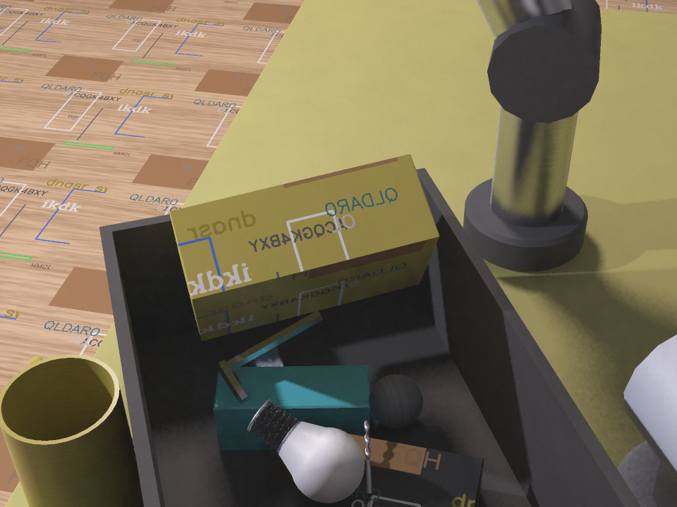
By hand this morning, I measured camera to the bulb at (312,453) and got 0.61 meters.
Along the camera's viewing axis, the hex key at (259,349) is 0.7 meters out.
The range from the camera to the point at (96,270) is 1.87 meters.
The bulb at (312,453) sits 0.61 meters from the camera.
